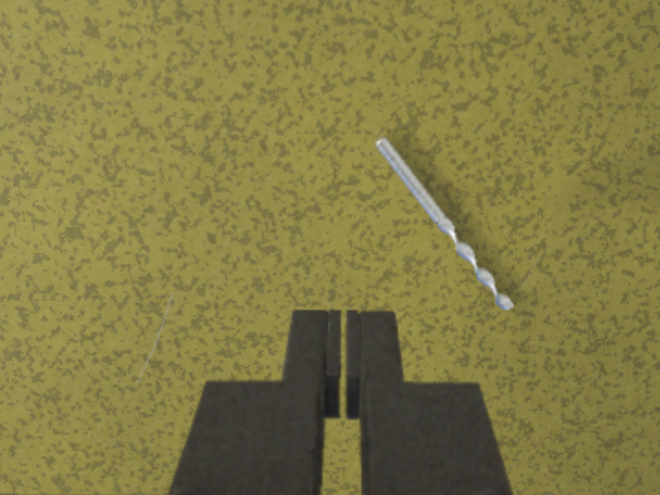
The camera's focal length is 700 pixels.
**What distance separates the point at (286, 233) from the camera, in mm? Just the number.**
173

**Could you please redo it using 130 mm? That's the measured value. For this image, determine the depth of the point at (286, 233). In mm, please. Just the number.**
130

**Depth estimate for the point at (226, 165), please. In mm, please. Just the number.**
126

